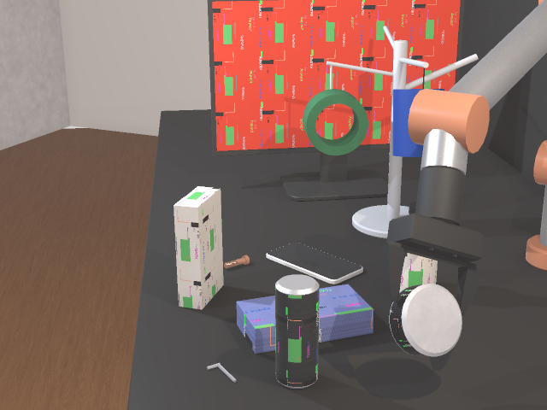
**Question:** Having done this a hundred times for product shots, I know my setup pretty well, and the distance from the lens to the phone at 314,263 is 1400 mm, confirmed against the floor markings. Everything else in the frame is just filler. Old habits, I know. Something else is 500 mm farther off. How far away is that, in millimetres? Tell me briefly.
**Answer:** That comes to 1900 mm.

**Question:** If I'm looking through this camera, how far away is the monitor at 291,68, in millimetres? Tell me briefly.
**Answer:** It's 1717 mm away.

